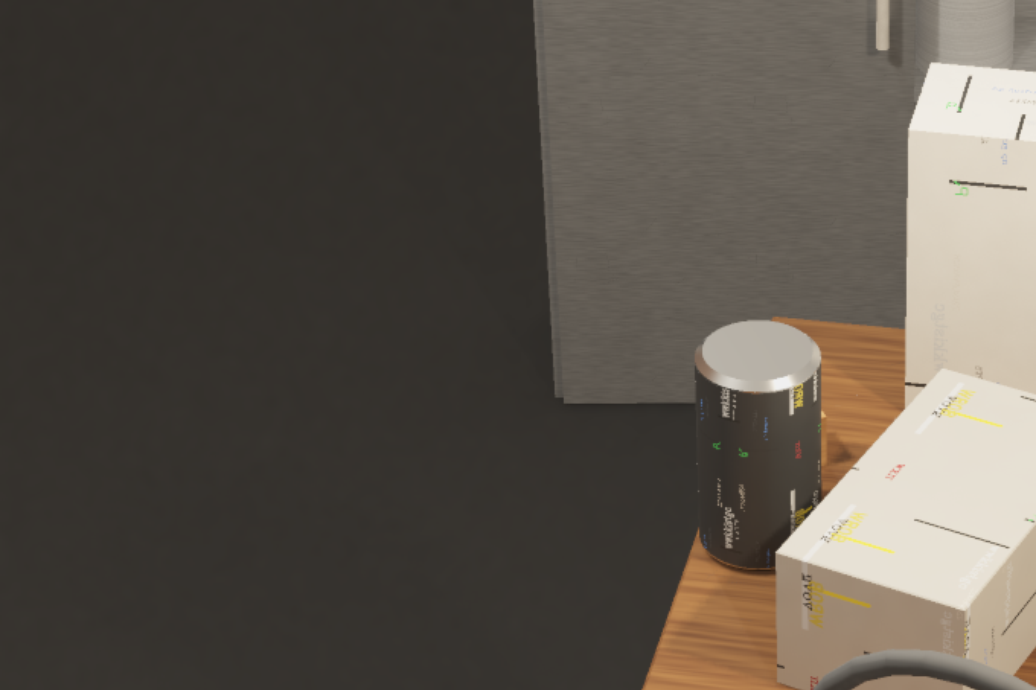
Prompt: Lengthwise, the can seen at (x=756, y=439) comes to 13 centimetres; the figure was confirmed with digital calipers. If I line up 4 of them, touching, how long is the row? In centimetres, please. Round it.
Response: 52 centimetres

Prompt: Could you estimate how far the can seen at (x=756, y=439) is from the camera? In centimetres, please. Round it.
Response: 188 centimetres

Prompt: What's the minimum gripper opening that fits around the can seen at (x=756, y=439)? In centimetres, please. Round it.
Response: 6 centimetres

